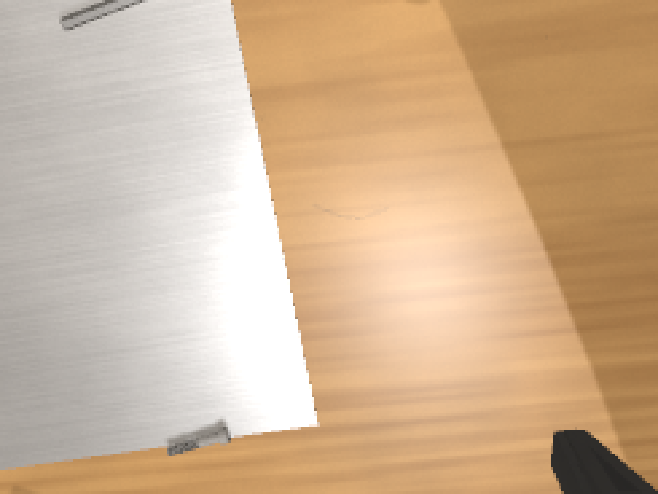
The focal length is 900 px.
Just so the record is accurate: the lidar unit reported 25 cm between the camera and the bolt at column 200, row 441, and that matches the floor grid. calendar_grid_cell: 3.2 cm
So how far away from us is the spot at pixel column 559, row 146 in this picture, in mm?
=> 217
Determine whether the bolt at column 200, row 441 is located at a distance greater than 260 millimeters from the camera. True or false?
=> false
